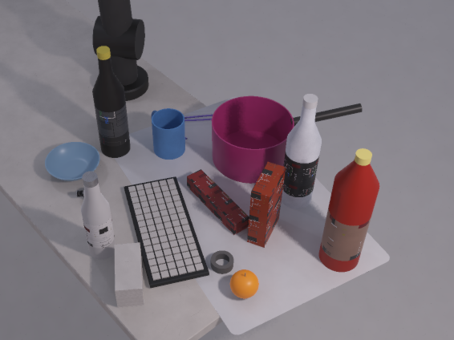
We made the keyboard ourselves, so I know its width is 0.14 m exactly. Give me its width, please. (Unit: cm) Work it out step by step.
Real size = 14.0 cm (your figure)
There's nothing to calculate: the width is 14.0 cm.
